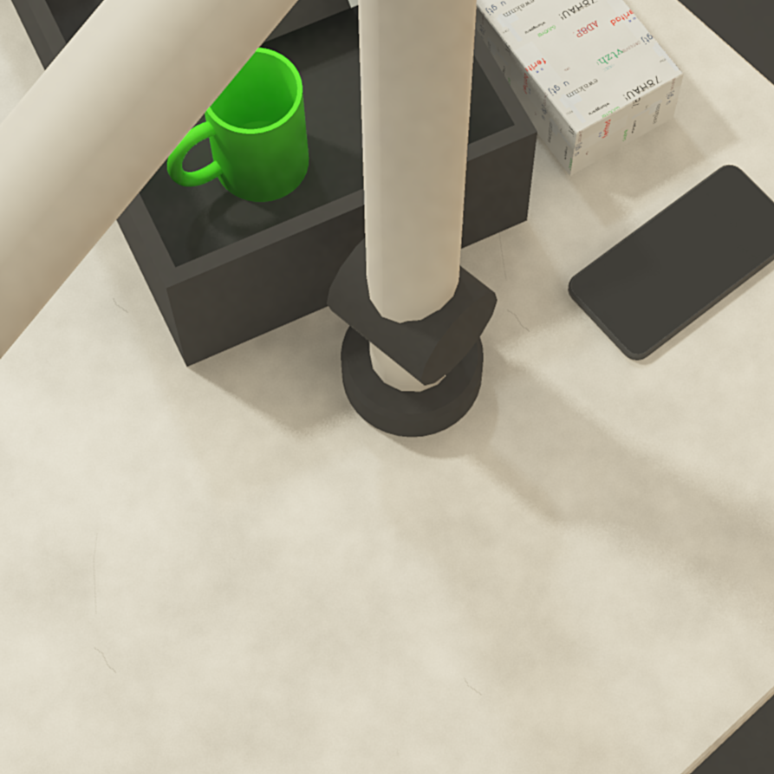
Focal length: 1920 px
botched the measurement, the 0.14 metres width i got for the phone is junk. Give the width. about 0.08 metres
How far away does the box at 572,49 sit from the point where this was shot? about 1.34 metres
